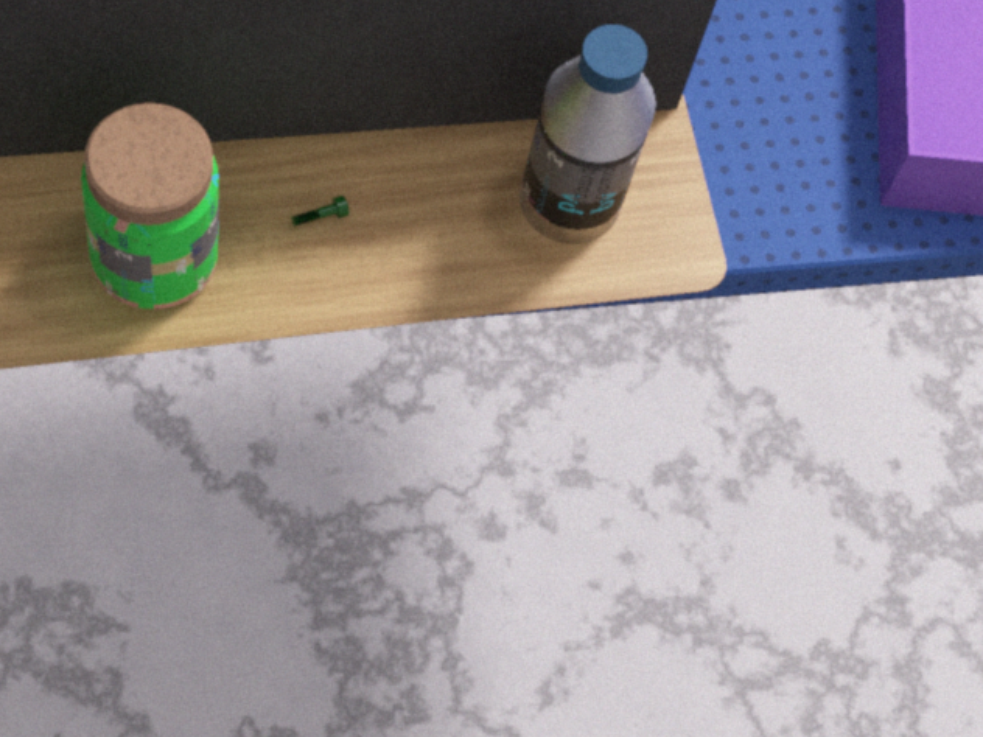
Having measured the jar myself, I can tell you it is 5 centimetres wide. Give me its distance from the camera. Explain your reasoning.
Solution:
True size = 5.0 cm (given)
Endpoints: (84, 206), (216, 206)
Size in the image = 216 - 84 = 132 px
Focal length ≈ 2100 px
Depth = focal length * true size / size in the image = 2100 * 5.0 / 132 = 79.5 cm
